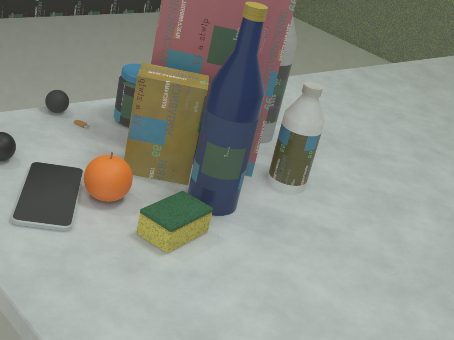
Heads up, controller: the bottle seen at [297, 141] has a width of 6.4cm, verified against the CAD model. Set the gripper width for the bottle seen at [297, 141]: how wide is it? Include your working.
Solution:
Physical size = 6.4 cm (given)
So the width is 6.4 cm.
